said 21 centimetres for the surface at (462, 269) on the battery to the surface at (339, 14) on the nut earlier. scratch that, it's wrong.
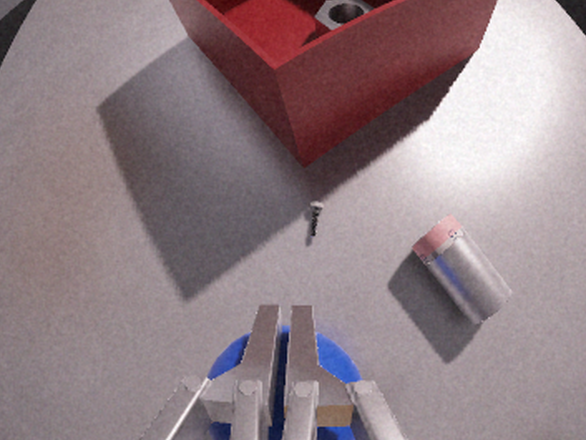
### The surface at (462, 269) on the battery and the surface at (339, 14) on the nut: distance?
18.9 centimetres

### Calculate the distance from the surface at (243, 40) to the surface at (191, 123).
10.6 centimetres

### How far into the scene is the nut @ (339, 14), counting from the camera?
19.9 centimetres

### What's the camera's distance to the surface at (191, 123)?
20.7 centimetres

